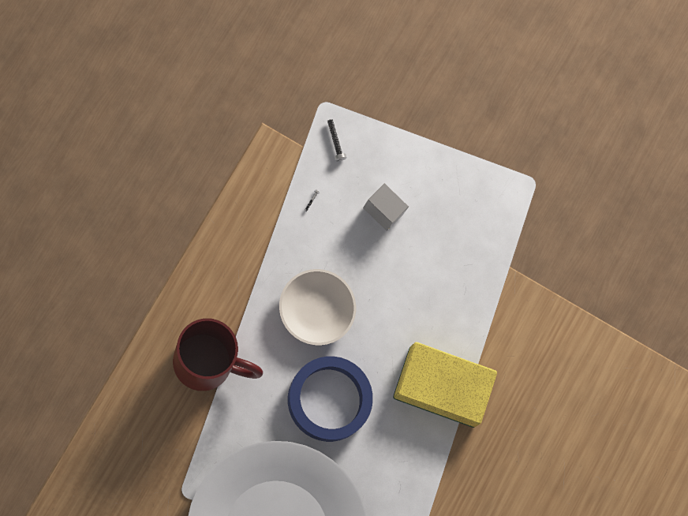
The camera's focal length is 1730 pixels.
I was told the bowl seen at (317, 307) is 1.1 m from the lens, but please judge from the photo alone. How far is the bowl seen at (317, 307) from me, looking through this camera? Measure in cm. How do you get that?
Actual span ≈ 9.3 cm
Edge pixels: (279, 306), (355, 306)
Span in the image = 355 − 279 = 76 px
Depth = focal length × actual span ÷ span in the image = 1730 × 9.3 ÷ 76 = 211.7 cm
